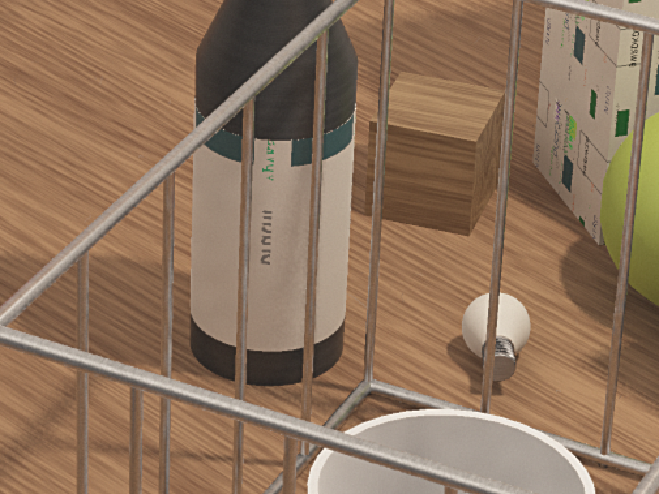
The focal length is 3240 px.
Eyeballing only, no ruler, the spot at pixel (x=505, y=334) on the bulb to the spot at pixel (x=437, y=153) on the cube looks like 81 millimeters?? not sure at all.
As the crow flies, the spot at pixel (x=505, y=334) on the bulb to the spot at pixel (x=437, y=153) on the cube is 104 millimeters.
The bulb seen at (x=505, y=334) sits 1151 millimeters from the camera.
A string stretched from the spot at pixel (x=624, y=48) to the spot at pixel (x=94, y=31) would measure 273 millimeters.
